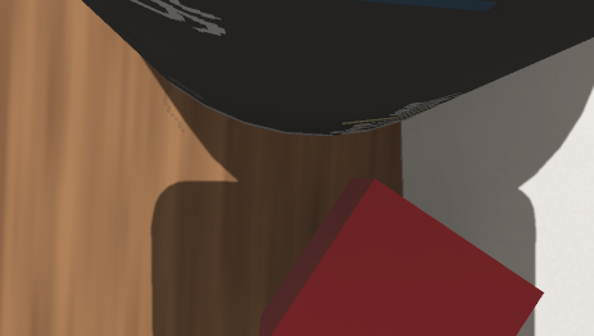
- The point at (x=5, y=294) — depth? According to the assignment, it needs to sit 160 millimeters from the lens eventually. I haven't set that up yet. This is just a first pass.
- Around 119 millimeters
